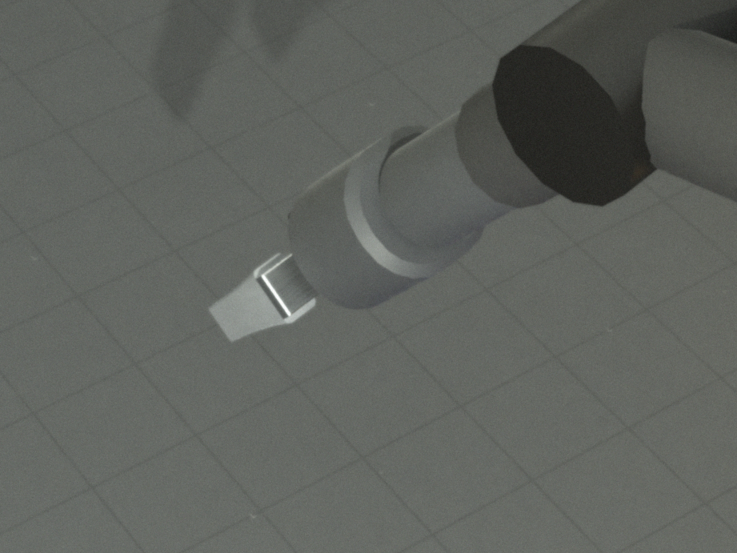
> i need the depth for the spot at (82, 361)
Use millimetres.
1231
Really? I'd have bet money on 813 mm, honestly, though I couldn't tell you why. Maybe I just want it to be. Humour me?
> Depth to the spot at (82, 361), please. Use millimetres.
1231
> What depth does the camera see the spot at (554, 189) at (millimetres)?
835
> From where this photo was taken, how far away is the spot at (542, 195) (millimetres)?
871
